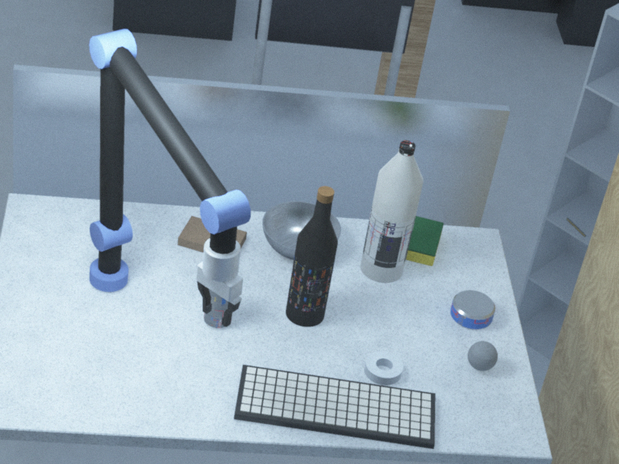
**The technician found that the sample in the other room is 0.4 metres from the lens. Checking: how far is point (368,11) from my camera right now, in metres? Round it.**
3.9 metres.

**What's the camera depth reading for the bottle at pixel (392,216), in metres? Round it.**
2.8 metres.

